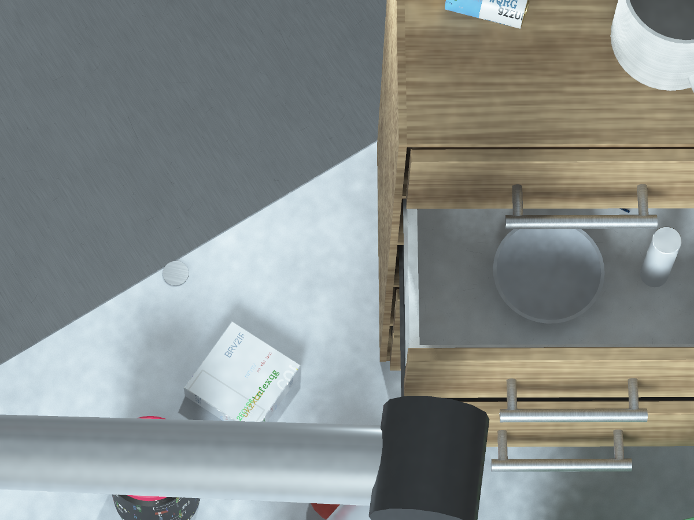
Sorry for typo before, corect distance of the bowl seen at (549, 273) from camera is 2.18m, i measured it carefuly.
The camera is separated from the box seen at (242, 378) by 2.47m.
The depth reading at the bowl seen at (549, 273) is 2.18m.
